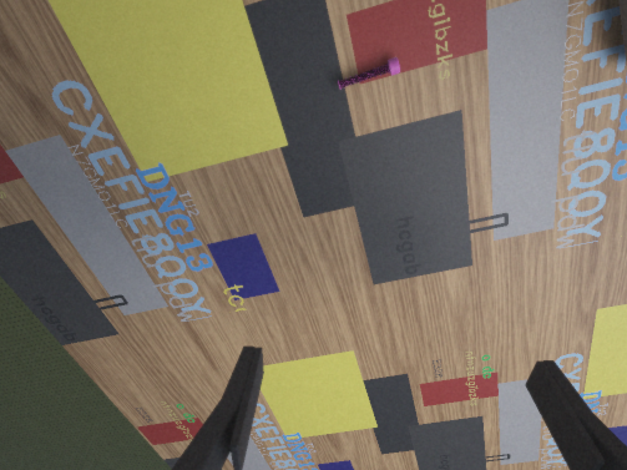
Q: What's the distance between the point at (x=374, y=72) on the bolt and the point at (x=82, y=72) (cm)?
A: Approx. 12.6 centimeters
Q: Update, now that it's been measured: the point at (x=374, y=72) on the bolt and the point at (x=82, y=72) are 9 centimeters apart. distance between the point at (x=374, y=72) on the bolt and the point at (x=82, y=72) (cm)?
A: 9 centimeters
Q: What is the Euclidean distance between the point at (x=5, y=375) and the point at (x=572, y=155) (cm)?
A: Approx. 126.4 centimeters
